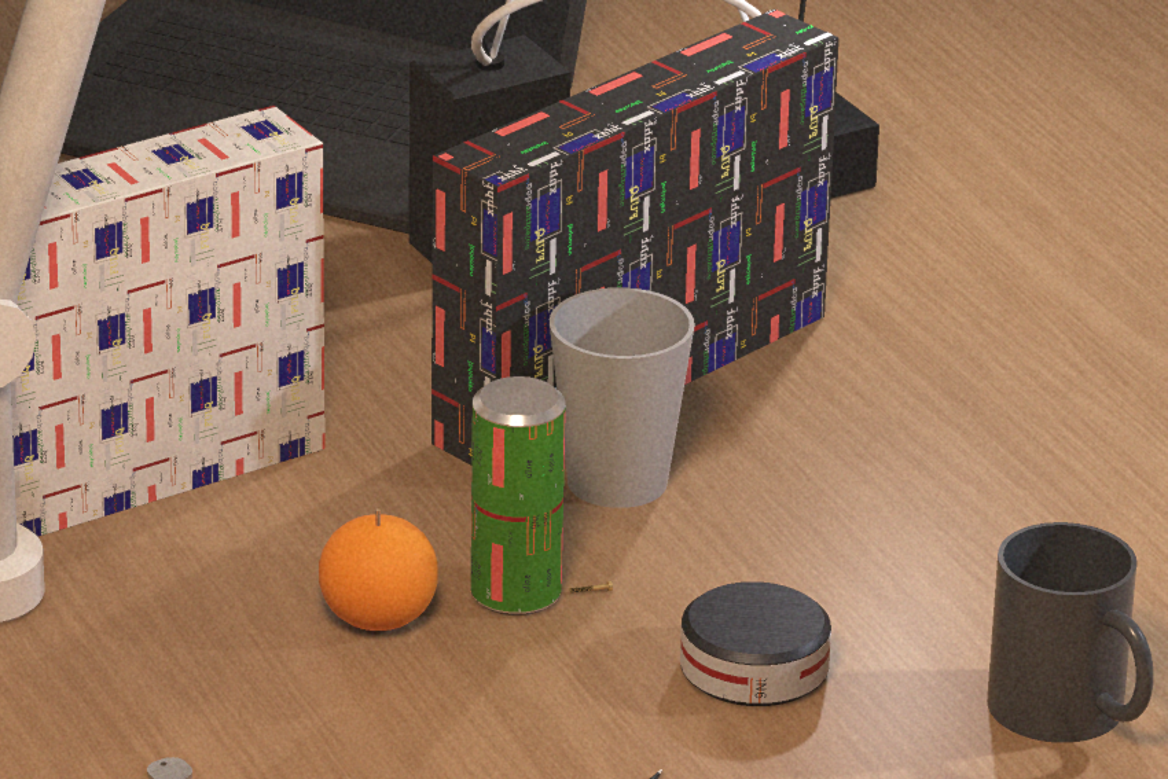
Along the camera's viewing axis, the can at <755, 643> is 9.4 feet out.
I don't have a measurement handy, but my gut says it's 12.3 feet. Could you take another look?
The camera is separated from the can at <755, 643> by 9.4 feet.
